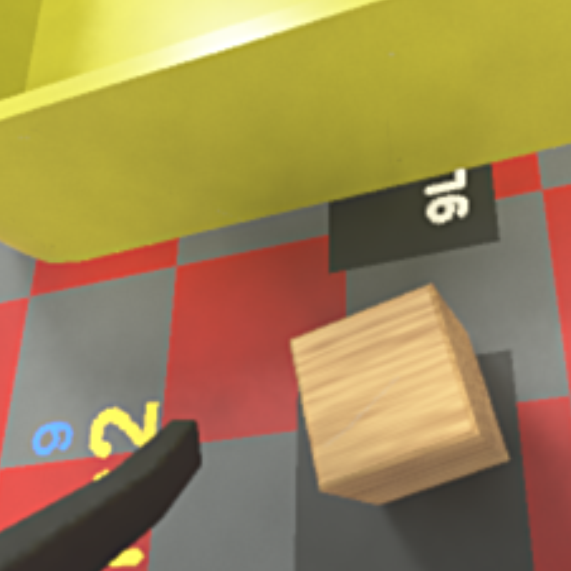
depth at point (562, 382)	13.6cm.
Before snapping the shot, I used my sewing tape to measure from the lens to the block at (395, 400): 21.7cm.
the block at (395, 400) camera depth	21.7cm.
